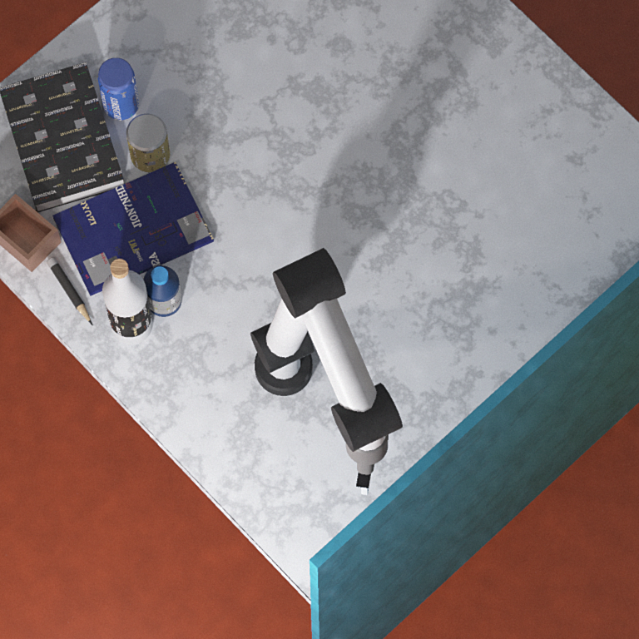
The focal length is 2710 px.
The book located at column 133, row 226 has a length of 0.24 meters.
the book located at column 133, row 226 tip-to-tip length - 0.24 meters
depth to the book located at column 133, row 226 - 4.81 meters
